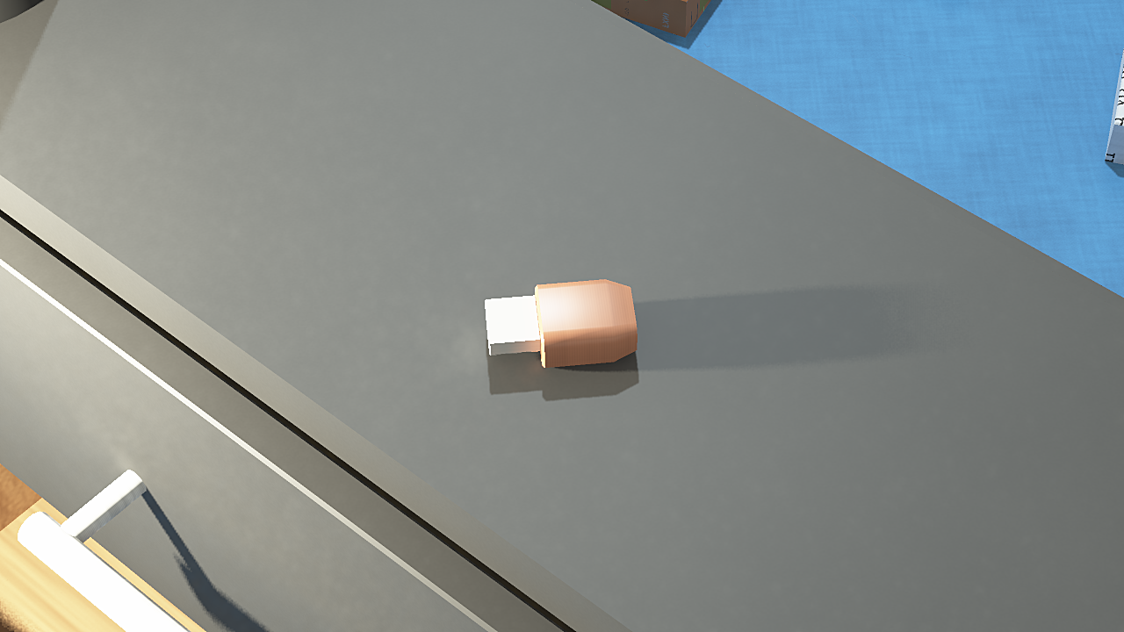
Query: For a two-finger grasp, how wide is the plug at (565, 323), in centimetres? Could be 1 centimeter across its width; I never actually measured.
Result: 2.1 cm.
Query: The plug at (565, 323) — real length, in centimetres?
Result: 3.6 cm.
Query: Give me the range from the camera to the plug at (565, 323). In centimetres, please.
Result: 50.5 cm.
